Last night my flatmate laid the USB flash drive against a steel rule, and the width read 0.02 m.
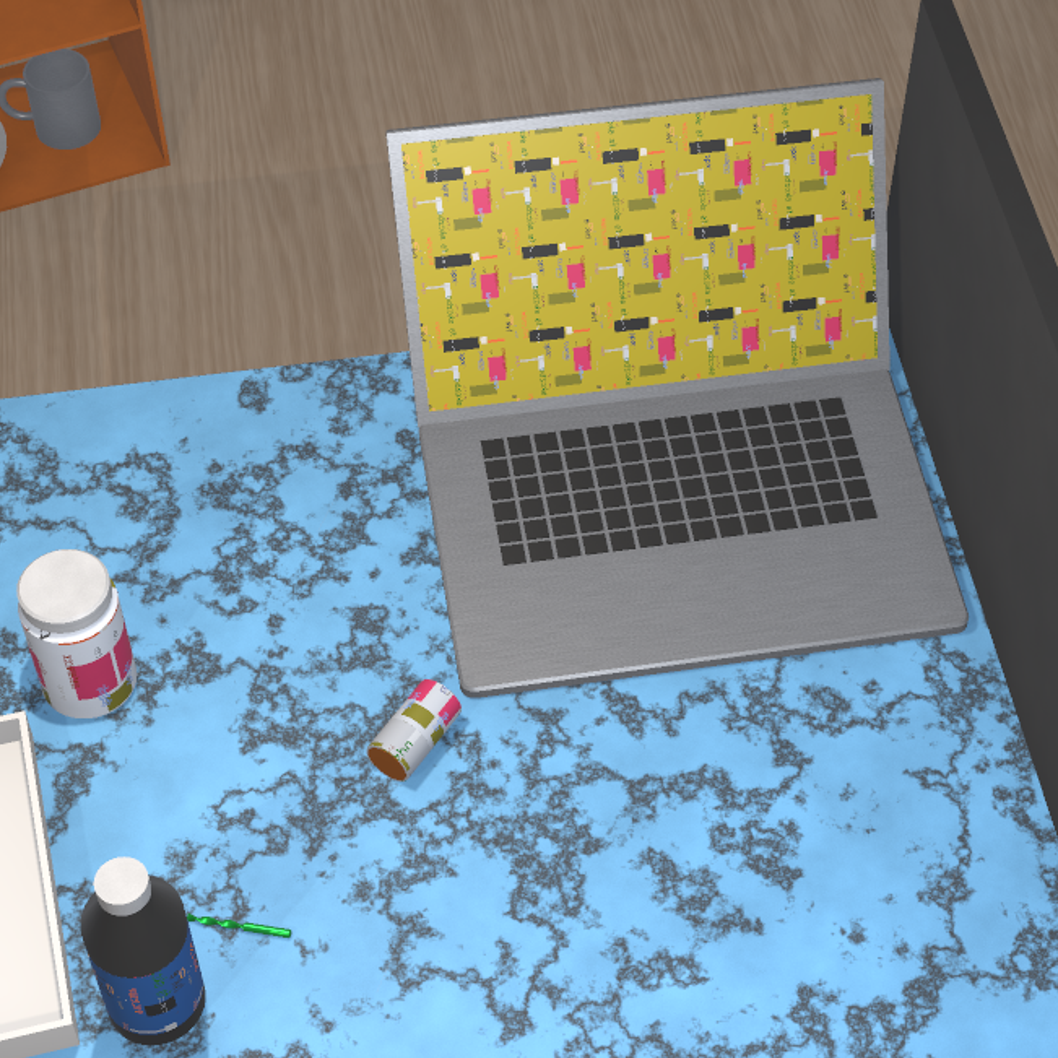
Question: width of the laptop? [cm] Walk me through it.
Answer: Distance: about 170.3 cm
Edge pixels: (416, 416), (888, 352)
Apparent size = sqrt((888 - 416)^2 + (416 - 352)^2) = 476 px
Focal length: about 2360 px
True size = distance * apparent size / focal length = 170.3 * 476 / 2360 = 34.3 cm
